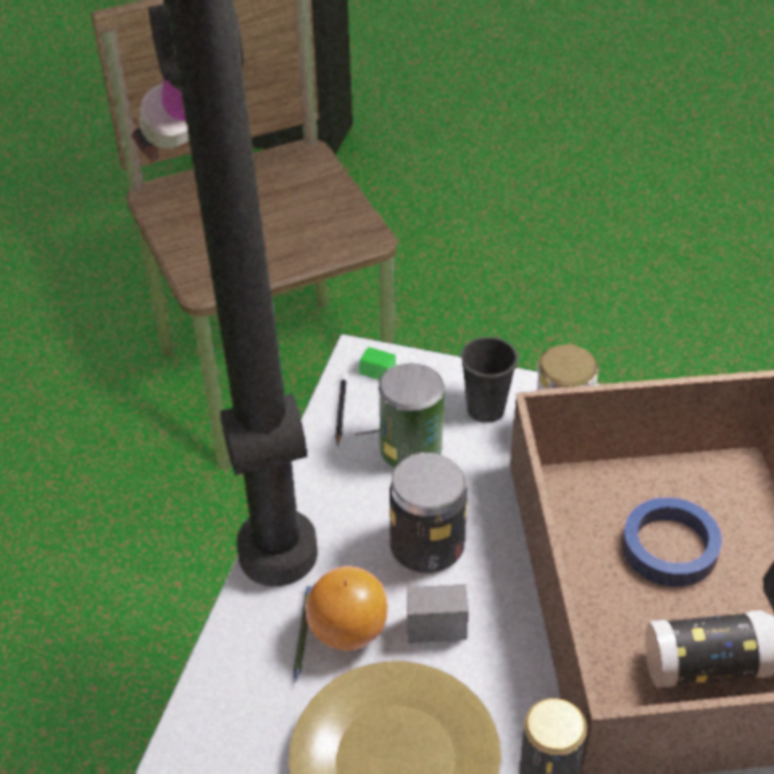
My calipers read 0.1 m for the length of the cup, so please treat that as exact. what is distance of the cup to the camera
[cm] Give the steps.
Physical size ≈ 10.0 cm (as stated)
Edges: (489, 337), (489, 423)
Apparent size = 423 − 337 = 86 px
Focal length ≈ 1290 px
Distance = focal length × physical size ÷ apparent size = 1290 × 10.0 ÷ 86 = 150.0 cm
